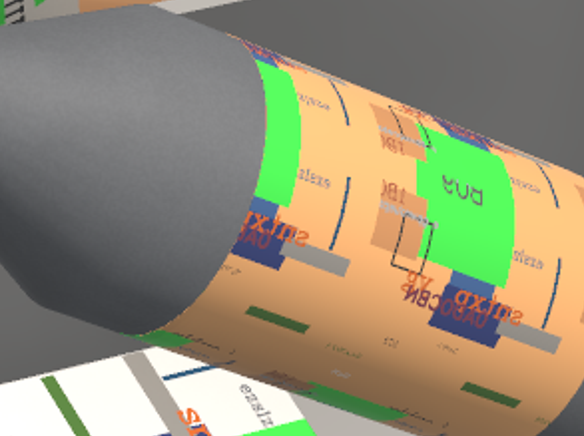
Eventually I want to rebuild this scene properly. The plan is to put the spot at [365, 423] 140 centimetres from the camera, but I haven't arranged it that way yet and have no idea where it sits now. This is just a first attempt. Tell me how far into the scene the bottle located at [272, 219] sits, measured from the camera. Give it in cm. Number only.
65.2
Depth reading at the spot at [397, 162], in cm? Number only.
67
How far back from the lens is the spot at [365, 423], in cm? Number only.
80.2
